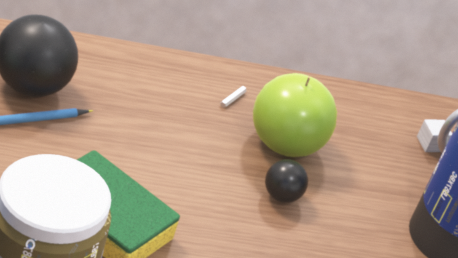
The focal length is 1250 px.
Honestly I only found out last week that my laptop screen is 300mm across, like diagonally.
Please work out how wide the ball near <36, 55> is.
73mm
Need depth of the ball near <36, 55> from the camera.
1102mm
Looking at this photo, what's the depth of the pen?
1124mm
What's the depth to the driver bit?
1232mm
